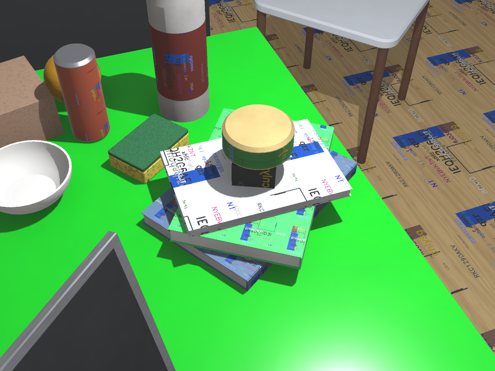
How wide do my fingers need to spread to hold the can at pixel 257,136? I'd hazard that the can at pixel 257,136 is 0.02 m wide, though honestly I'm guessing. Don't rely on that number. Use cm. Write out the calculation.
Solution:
Distance ~ 68.6 cm
Endpoints: (222, 137), (294, 137)
Size in pixels = 294 - 222 = 72 px
Focal length ~ 600 px
Actual size = distance * size in pixels / focal length = 68.6 * 72 / 600 = 8.2 cm
